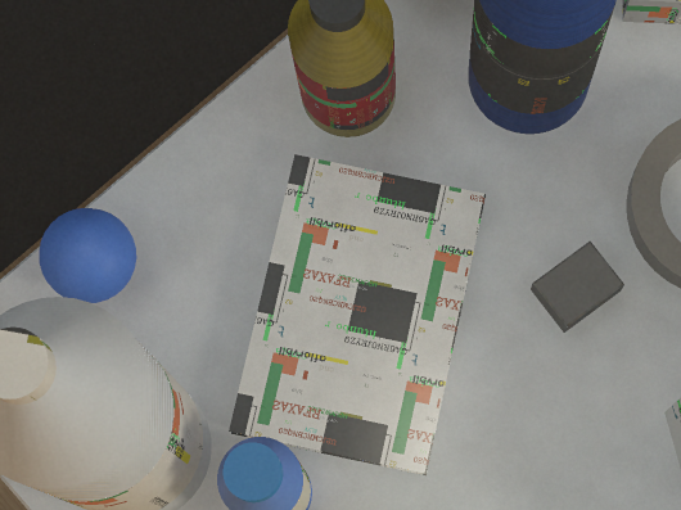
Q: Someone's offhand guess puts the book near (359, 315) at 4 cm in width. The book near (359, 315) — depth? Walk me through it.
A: True span ≈ 11.8 cm
Endpoints: (262, 293), (456, 334)
Span in pixels = √((456 - 262)² + (334 - 293)²) = 198 px
Focal length ≈ 1640 px
Depth = focal length × true span / span in pixels = 1640 × 11.8 / 198 = 97.7 cm
